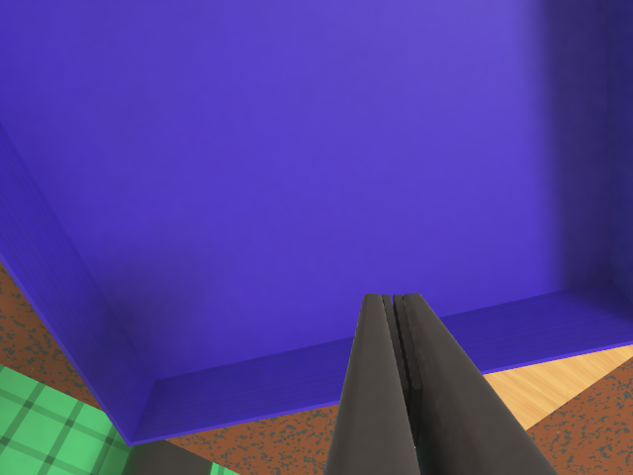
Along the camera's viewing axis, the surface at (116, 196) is 10.6 inches out.
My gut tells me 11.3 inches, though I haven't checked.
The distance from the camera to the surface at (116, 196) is 10.6 inches.
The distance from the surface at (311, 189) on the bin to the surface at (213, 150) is 2.1 inches.
